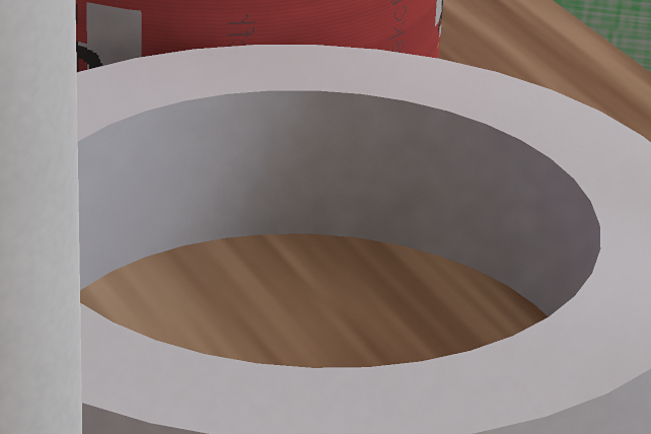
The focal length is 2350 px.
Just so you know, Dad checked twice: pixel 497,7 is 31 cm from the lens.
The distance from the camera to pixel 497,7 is 31 cm.
